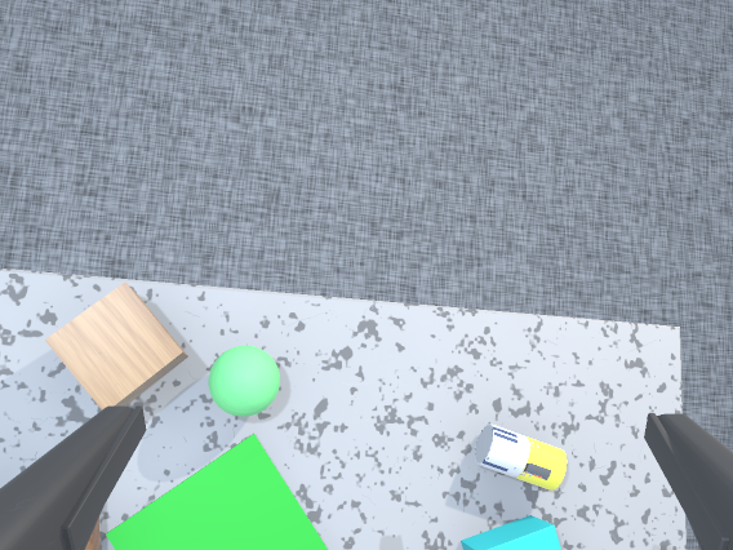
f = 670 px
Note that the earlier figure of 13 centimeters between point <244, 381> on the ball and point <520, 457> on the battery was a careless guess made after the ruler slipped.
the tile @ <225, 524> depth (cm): 39
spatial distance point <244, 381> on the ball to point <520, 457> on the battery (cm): 17
